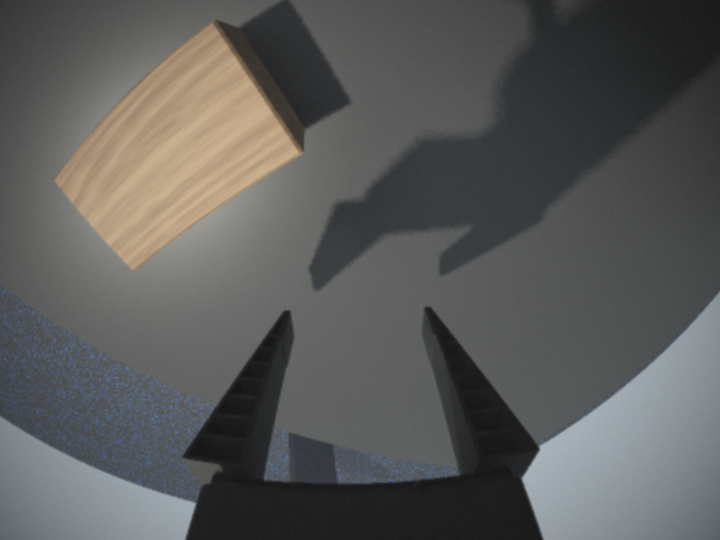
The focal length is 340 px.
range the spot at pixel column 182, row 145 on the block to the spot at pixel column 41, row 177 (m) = 0.123
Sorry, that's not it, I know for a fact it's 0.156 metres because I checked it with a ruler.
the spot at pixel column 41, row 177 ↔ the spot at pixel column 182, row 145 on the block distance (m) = 0.156
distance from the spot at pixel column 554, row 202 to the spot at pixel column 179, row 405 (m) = 2.889
